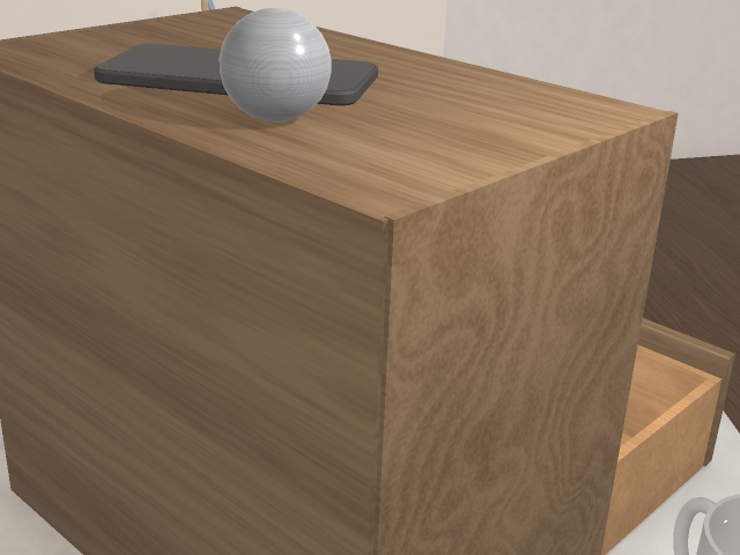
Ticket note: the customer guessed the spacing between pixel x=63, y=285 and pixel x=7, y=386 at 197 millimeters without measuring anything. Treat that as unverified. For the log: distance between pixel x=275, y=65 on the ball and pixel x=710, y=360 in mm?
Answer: 484 millimeters
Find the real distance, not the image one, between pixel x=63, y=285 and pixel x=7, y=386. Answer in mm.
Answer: 154 millimeters
